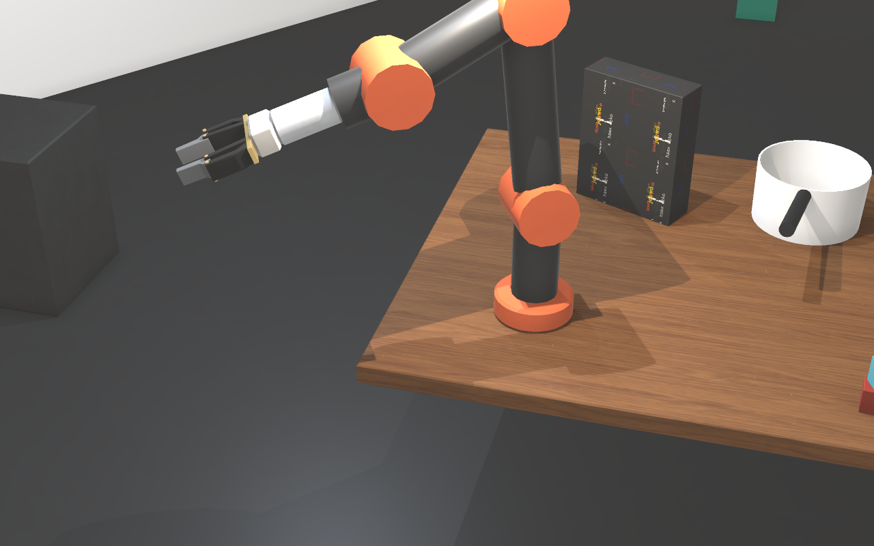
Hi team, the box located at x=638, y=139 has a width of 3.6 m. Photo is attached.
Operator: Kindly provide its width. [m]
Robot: Roughly 0.18 m. The 3.6 m figure must have the wrong number or unit.
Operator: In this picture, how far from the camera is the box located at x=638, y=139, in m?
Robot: 1.95 m.
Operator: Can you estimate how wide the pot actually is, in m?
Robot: 0.16 m.
